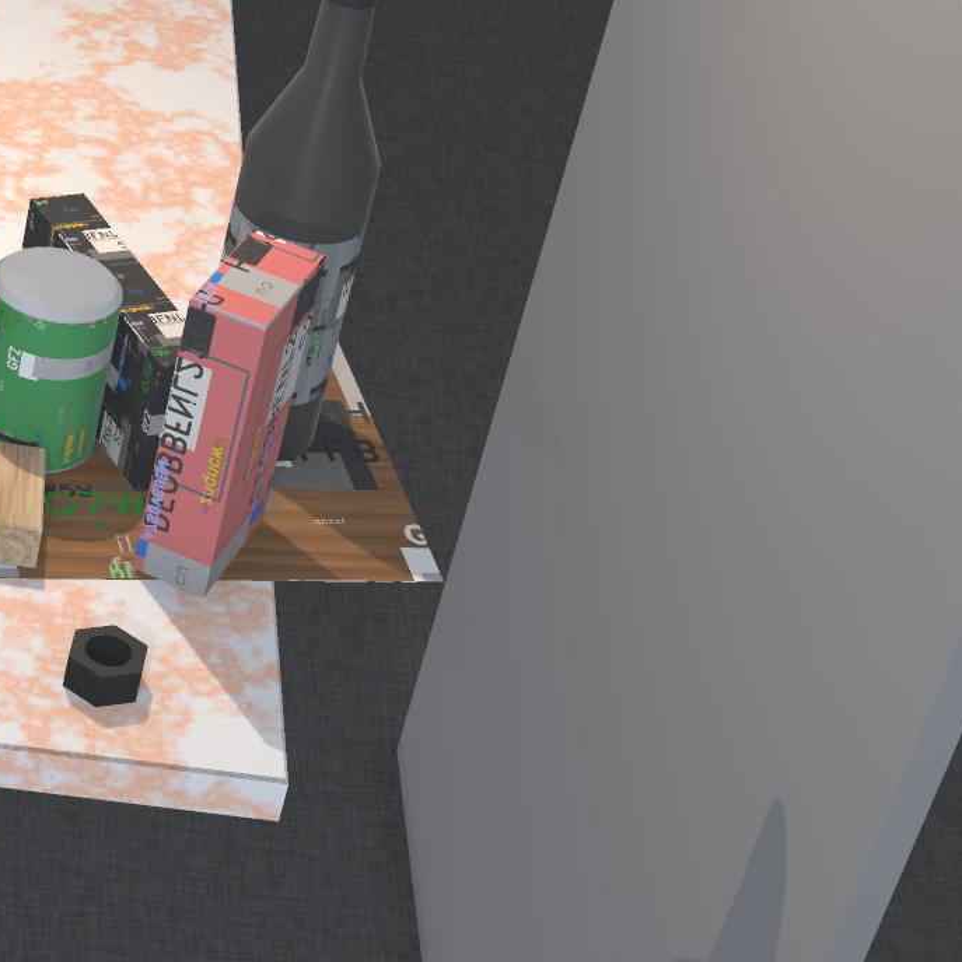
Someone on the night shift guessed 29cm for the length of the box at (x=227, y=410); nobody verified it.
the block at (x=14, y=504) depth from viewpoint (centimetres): 158
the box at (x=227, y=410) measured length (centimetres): 20
